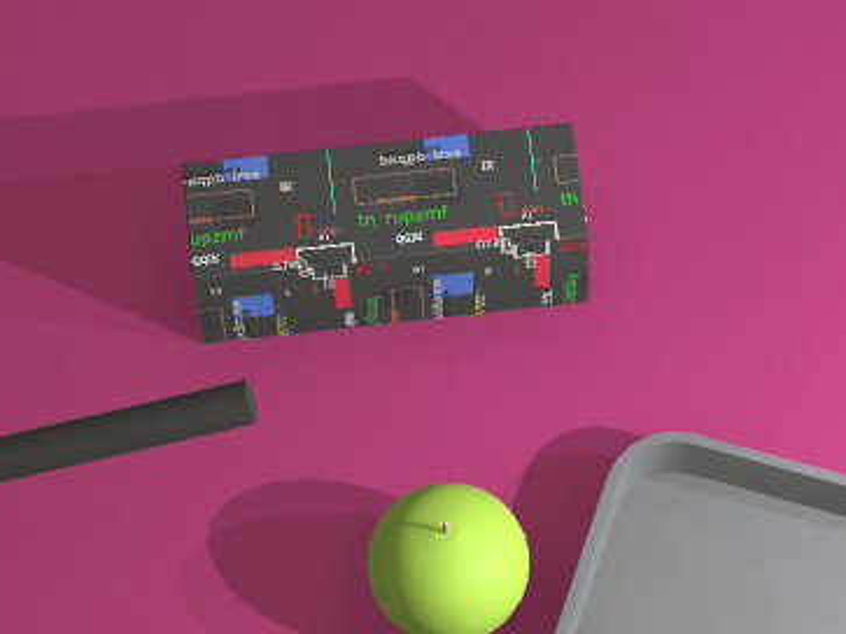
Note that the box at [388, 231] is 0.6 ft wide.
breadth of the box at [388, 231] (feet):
0.6
